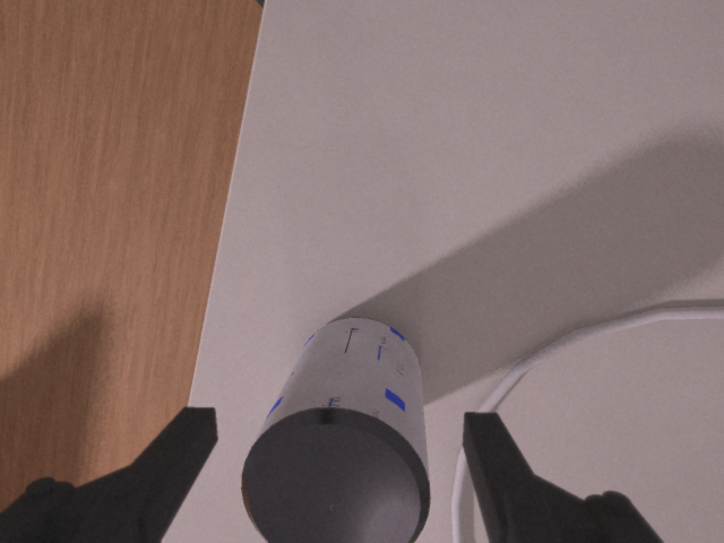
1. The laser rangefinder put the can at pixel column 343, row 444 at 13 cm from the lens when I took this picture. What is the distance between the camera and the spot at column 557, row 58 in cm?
About 17.8 cm.
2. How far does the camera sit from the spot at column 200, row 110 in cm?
About 72.7 cm.
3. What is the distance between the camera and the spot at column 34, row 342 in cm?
About 84.9 cm.
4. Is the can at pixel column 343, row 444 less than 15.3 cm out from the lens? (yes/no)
Yes.
